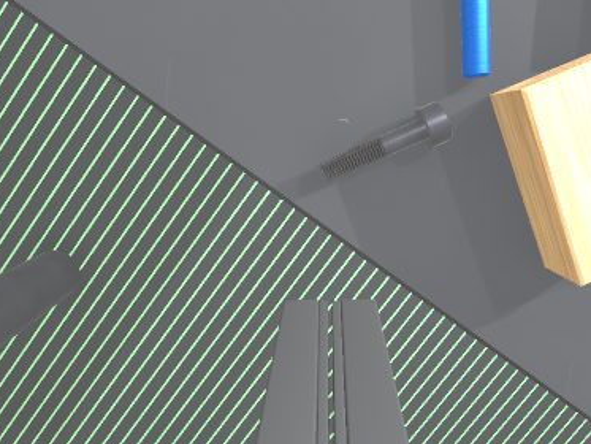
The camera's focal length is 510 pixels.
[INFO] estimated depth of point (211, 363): 39 in
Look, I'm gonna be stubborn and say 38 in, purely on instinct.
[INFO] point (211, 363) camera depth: 39 in
